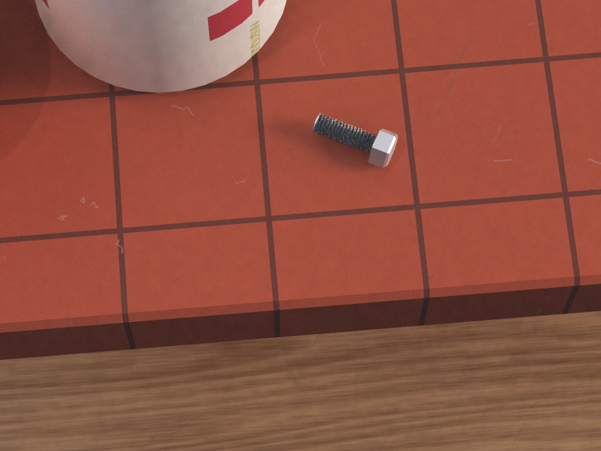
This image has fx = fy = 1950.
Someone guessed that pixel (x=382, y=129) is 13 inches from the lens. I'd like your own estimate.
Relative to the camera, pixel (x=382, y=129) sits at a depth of 21 inches.
